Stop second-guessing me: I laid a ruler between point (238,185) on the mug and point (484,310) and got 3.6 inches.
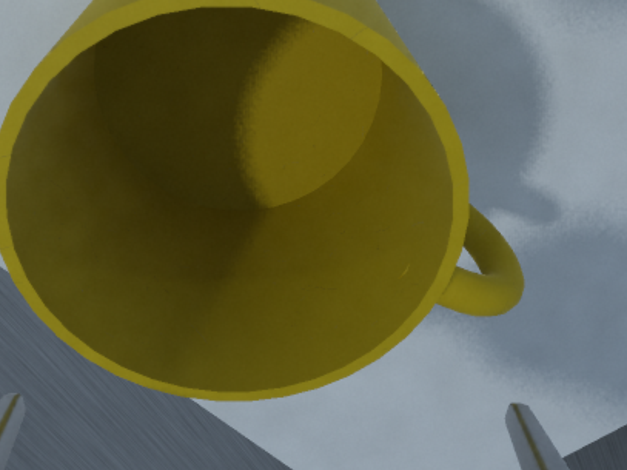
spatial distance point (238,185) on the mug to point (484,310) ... 3.6 inches
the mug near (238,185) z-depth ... 8.4 inches
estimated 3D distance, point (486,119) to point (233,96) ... 3.1 inches
